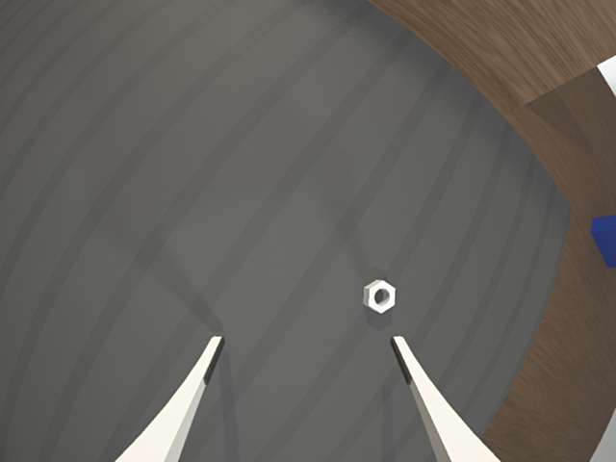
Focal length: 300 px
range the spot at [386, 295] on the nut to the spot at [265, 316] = 3 inches
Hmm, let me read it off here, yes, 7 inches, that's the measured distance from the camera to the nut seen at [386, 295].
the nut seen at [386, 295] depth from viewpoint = 7 inches
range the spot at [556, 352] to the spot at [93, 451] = 97 inches
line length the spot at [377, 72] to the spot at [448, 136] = 3 inches
